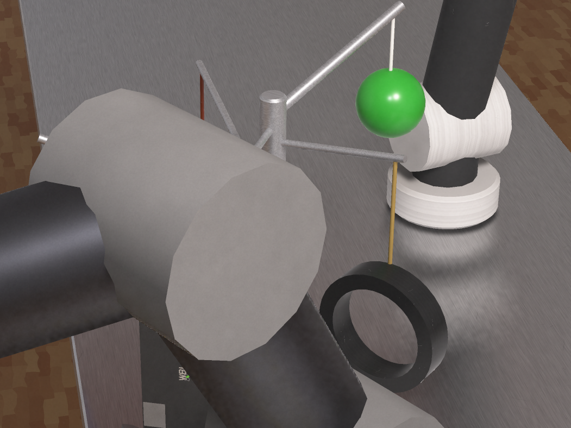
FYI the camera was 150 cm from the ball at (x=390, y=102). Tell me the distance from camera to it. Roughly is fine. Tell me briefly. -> 150 cm.
